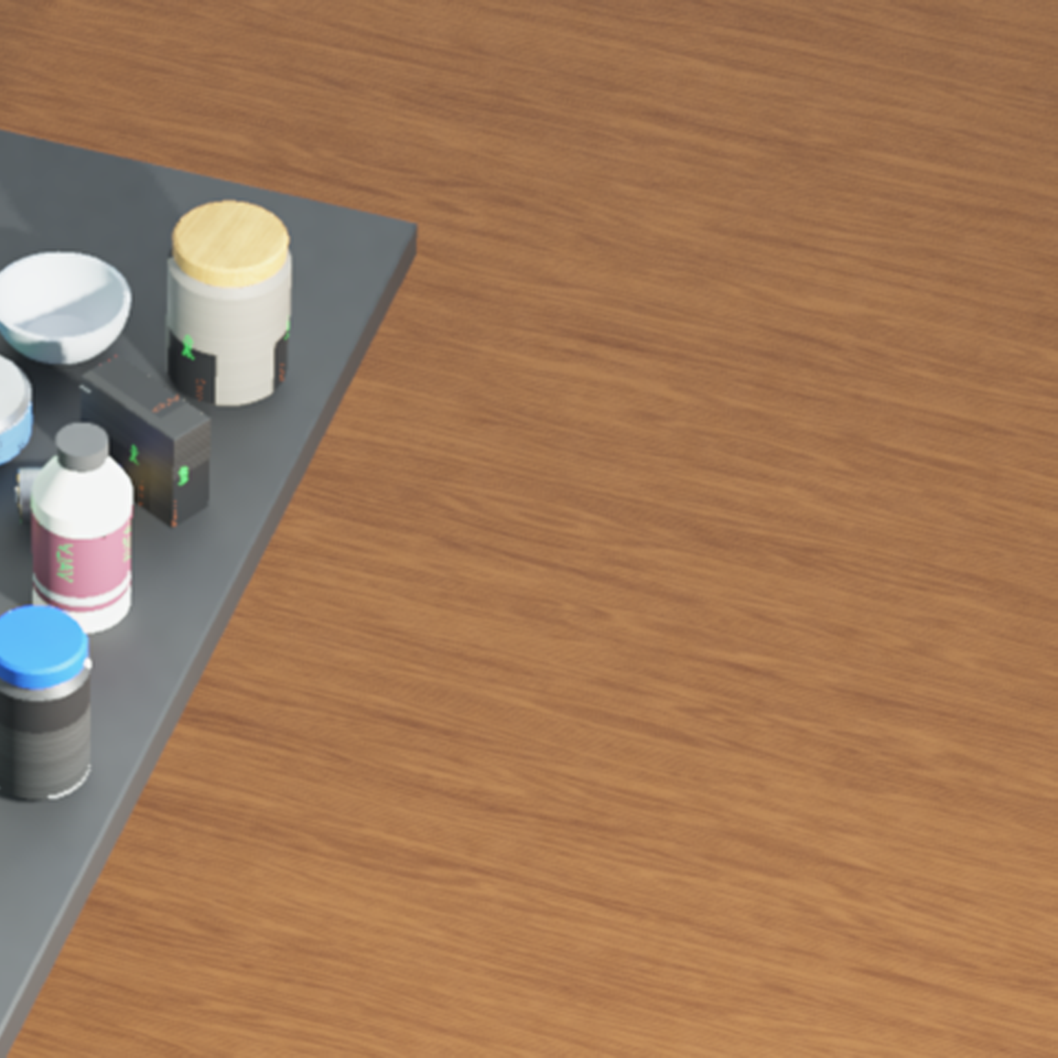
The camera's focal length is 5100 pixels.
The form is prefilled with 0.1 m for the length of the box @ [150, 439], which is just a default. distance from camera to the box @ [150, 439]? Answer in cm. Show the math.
Real size ≈ 10.5 cm
Edges: (106, 361), (202, 507)
Apparent size = √((202 − 106)² + (507 − 361)²) = 175 px
Depth = focal length × real size ÷ apparent size = 5100 × 10.5 ÷ 175 = 306.0 cm
